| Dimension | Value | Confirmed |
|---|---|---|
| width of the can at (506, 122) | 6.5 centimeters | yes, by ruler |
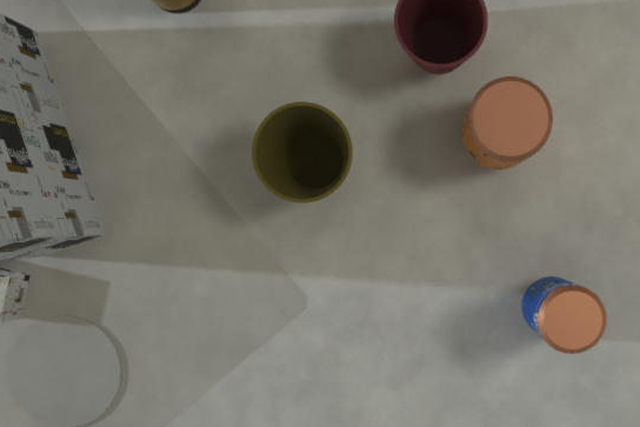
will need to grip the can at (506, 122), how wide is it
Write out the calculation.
Real size = 6.5 cm (given)
No estimate is needed, so the answer is 6.5 cm.
